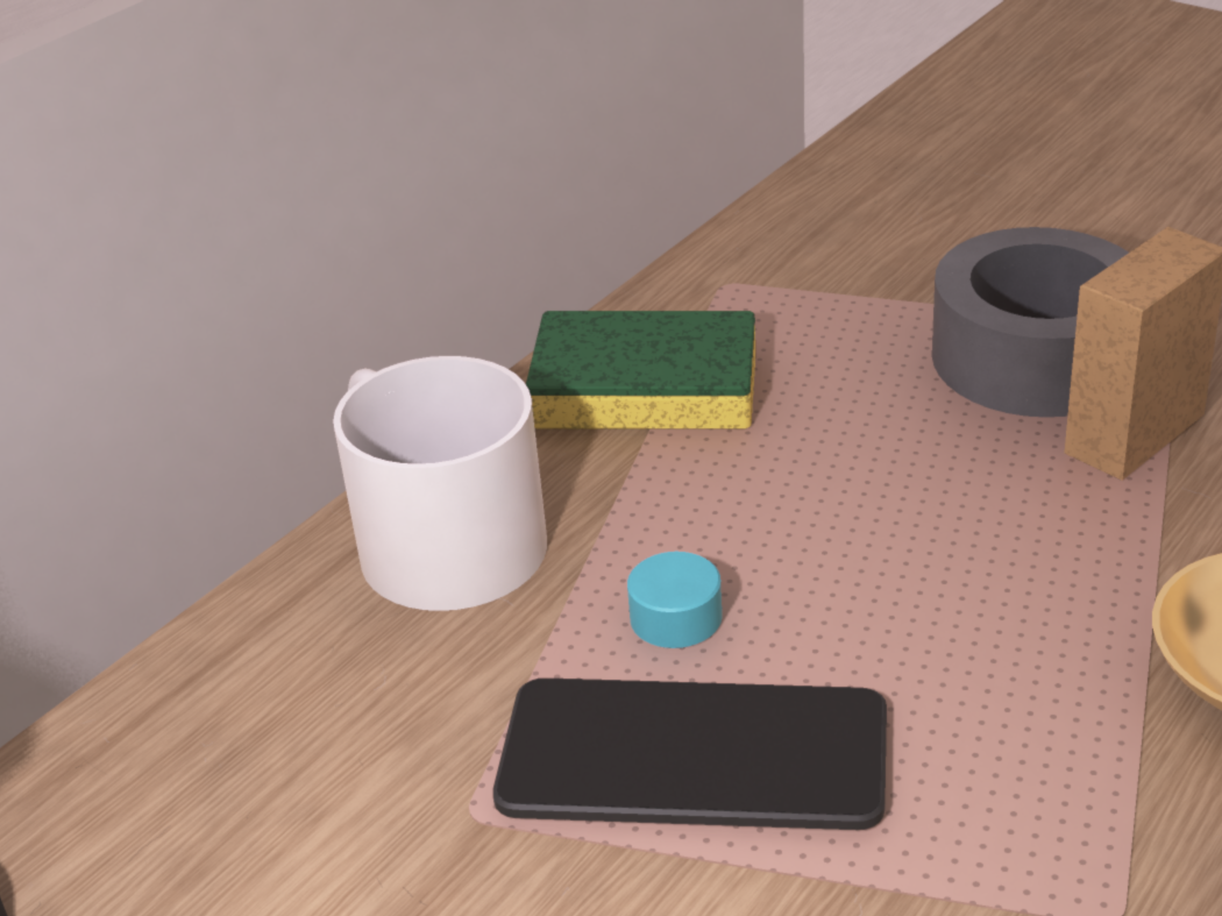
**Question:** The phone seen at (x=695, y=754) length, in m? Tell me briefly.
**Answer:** Around 0.155 meters, longest side.

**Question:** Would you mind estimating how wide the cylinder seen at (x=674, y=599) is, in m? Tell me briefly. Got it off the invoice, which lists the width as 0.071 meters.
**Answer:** 0.071 meters

